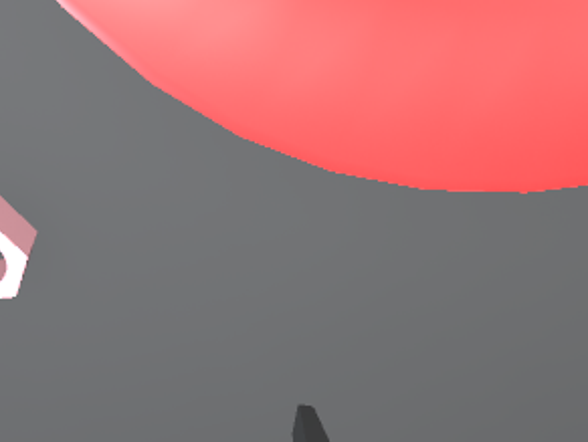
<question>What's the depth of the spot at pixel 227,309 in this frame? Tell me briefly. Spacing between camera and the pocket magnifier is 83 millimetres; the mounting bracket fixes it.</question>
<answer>Close to 204 millimetres.</answer>
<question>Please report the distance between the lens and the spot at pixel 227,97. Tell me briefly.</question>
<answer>Depth: 148 millimetres.</answer>
